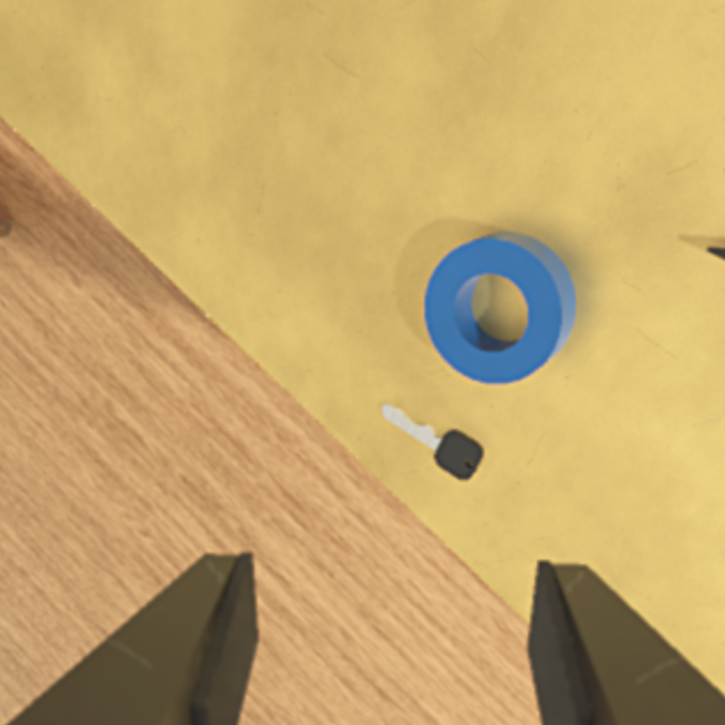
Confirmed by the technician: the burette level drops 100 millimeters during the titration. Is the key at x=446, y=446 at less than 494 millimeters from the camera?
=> Yes.
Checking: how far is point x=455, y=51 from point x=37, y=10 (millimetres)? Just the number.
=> 230
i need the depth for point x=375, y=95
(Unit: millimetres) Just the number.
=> 355
